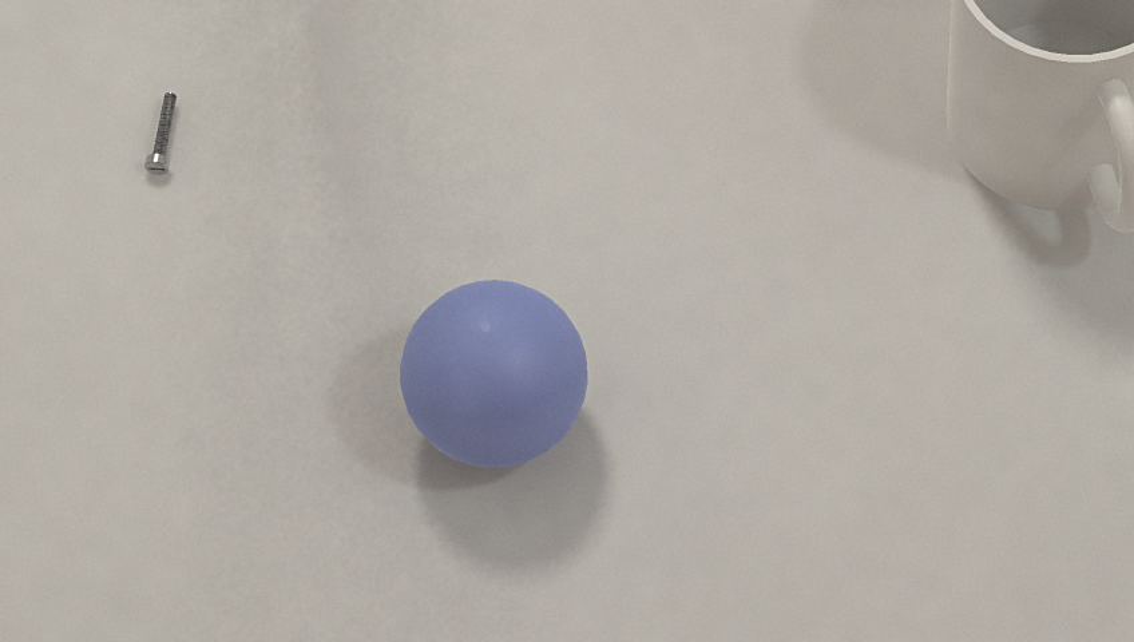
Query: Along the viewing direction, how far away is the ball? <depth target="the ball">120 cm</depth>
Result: 120 cm.
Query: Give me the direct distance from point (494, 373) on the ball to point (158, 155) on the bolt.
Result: 19 cm.
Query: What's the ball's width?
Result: 6 cm.
